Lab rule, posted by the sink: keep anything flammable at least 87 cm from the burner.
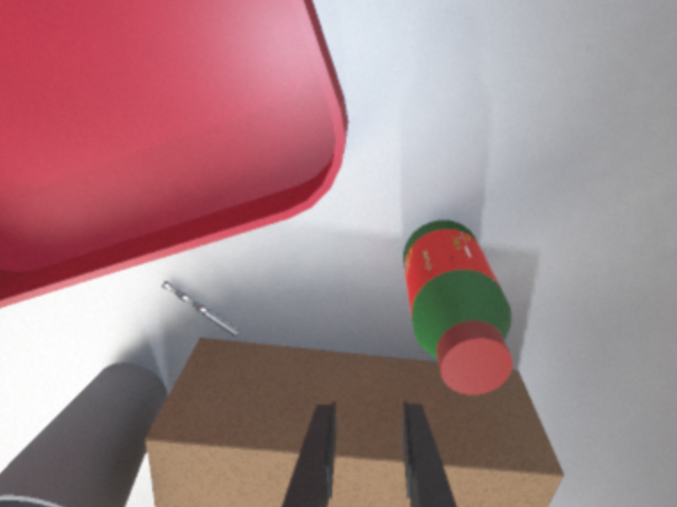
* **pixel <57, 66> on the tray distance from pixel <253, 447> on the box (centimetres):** 21.8
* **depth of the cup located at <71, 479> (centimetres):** 24.5
